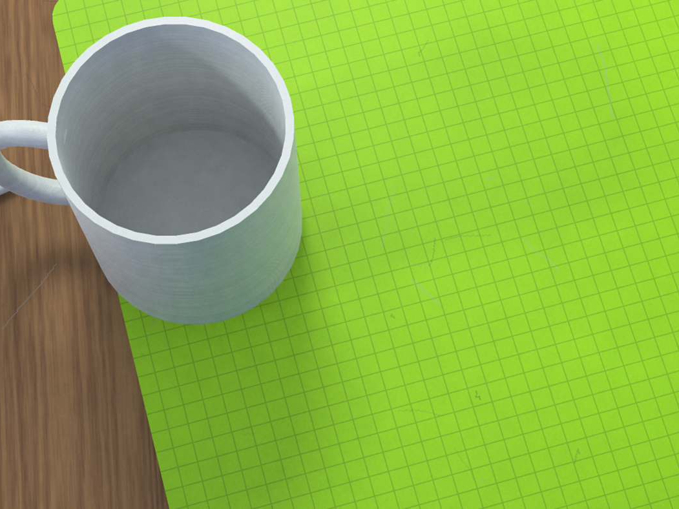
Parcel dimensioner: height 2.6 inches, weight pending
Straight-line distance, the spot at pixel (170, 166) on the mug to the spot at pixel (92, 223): 4.4 inches.
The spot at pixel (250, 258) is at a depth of 22.9 inches.
